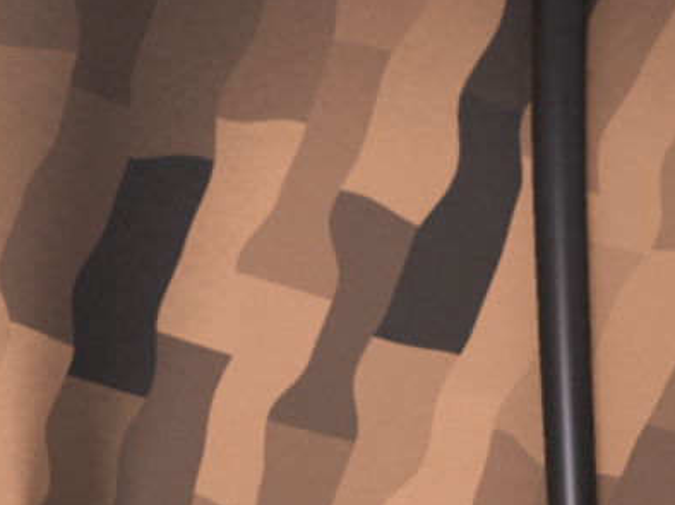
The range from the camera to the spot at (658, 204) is 112 millimetres.
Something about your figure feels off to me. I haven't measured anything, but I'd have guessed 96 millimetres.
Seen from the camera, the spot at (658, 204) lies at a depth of 112 millimetres.
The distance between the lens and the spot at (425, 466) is 119 millimetres.
